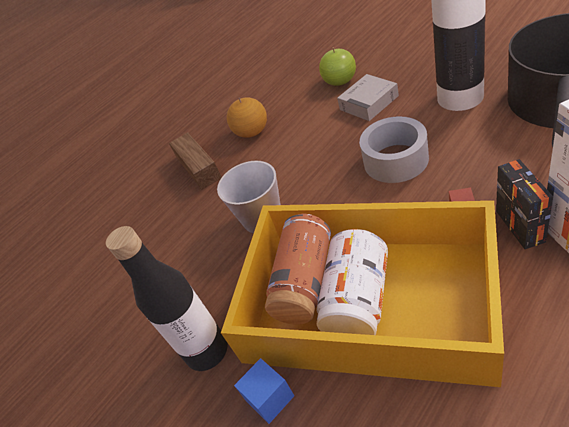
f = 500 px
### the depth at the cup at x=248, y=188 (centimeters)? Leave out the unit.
79.7

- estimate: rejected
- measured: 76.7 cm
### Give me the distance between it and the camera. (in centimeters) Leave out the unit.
76.7

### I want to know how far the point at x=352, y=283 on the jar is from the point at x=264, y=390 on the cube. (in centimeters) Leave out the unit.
14.8

